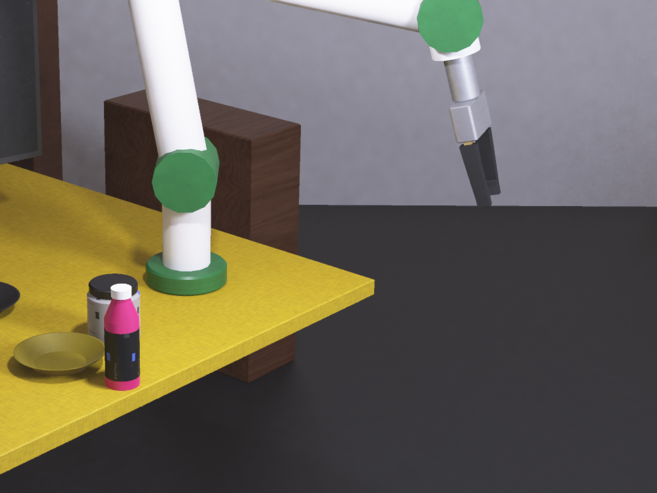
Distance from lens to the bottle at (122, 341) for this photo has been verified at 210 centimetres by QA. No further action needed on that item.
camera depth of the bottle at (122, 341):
210 centimetres
